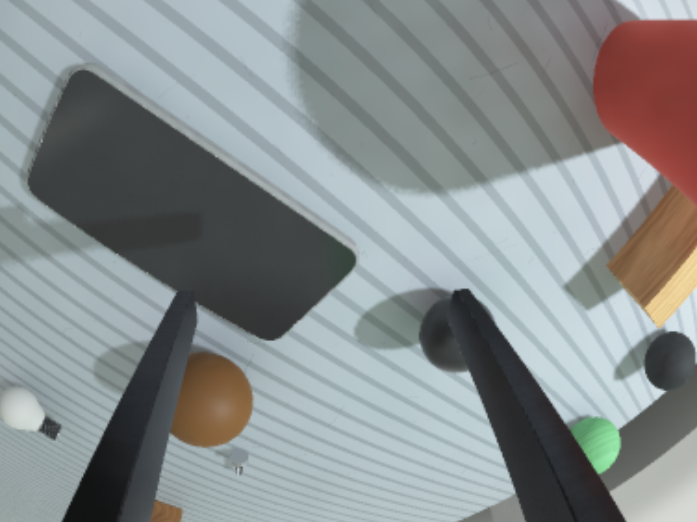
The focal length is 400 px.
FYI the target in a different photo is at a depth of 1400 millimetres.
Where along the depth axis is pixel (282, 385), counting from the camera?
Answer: It's about 239 millimetres away.
